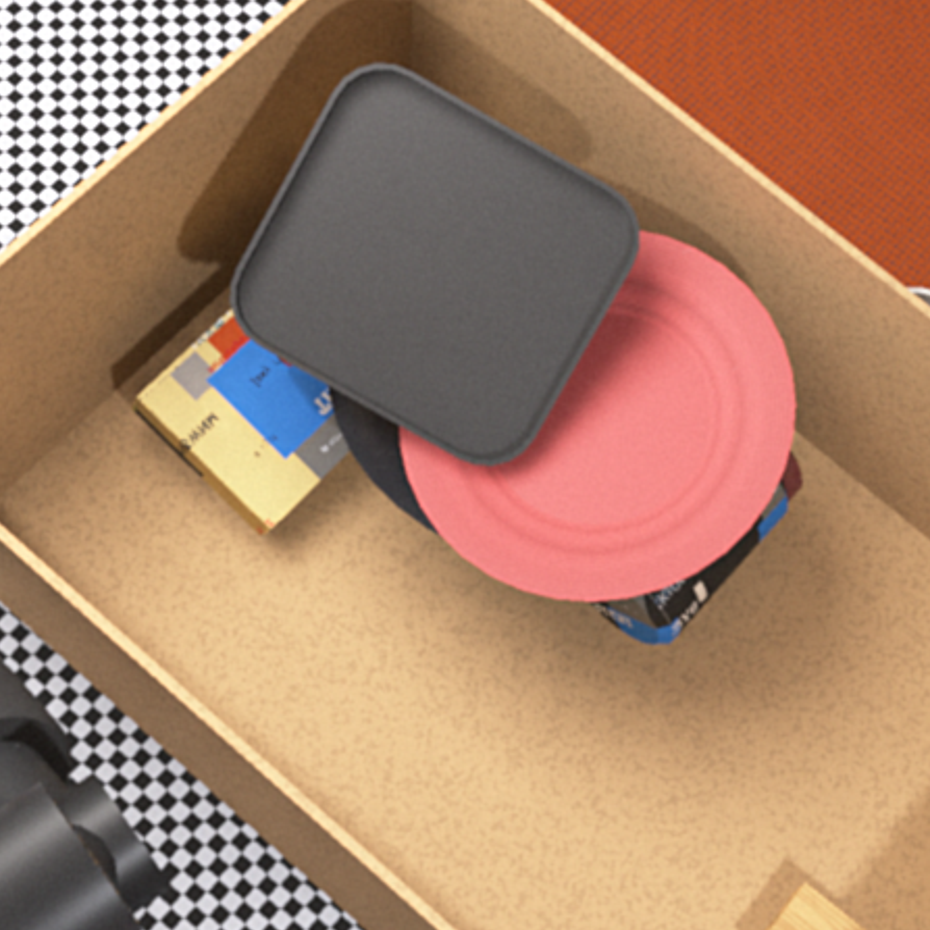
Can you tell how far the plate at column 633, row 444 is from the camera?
107.3 cm
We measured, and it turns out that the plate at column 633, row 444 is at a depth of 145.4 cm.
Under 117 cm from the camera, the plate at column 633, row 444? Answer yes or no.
no
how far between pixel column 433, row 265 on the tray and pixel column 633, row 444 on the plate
19.2 cm
